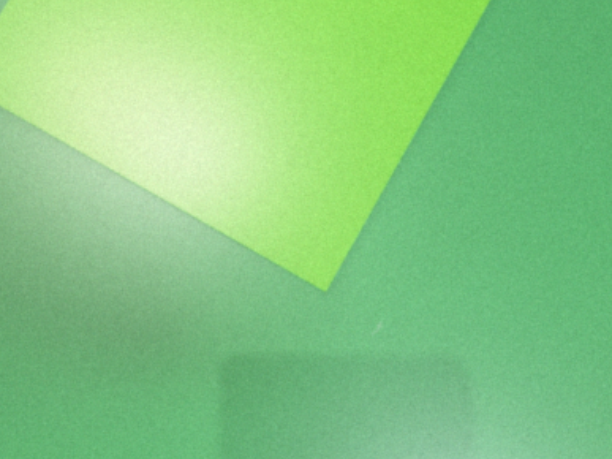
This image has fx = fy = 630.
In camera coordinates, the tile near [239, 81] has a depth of 16cm.
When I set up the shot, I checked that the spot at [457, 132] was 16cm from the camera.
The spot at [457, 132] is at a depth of 16cm.
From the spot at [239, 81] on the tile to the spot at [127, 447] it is 9cm.
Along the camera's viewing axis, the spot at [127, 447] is 15cm out.
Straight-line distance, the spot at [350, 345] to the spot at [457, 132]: 6cm.
